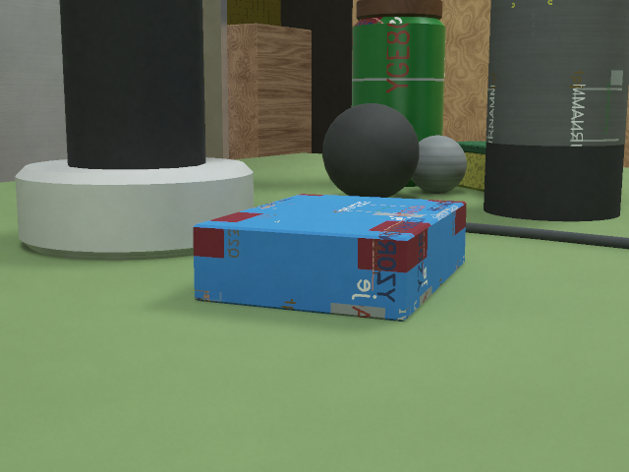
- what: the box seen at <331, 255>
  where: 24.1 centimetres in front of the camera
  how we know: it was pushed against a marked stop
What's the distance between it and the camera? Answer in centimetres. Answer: 24.1 centimetres
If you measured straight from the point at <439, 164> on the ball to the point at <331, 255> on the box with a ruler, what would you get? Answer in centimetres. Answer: 30.8 centimetres
